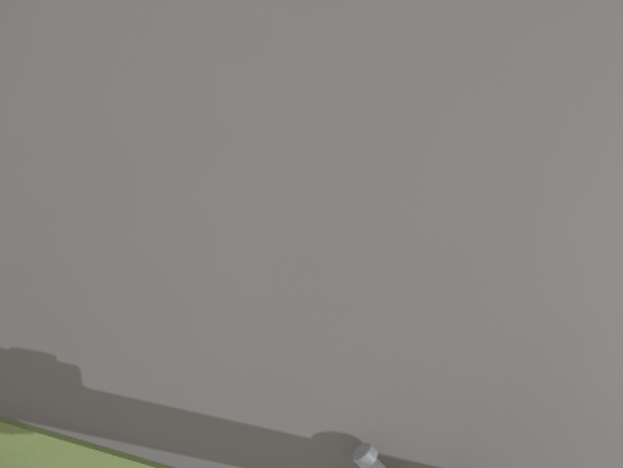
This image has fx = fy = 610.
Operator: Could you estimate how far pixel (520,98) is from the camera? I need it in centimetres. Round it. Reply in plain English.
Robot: Somewhere near 13cm.
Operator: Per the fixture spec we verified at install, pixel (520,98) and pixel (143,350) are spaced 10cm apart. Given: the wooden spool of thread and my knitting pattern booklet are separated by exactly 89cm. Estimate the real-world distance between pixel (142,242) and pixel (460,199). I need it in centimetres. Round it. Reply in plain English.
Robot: 7cm
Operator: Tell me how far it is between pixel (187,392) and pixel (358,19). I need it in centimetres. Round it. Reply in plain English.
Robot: I get 9cm.
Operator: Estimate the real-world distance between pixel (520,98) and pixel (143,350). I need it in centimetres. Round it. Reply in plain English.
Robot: 10cm
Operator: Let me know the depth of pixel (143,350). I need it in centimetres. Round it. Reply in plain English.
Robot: 14cm from the camera.
